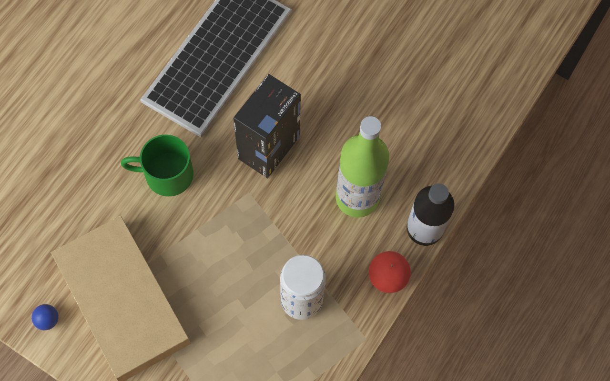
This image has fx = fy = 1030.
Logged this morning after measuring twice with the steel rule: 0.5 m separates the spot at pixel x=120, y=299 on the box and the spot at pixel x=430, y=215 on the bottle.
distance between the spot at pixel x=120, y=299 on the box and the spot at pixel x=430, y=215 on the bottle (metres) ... 0.5
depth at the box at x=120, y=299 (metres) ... 1.6
